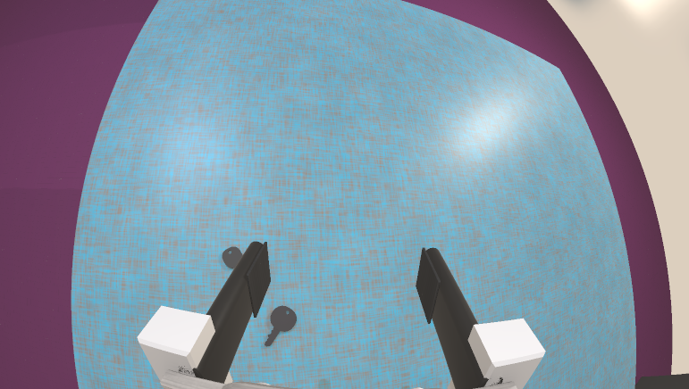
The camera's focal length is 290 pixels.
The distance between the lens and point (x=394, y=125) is 42 centimeters.
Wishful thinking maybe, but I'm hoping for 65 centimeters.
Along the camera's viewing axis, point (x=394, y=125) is 42 centimeters out.
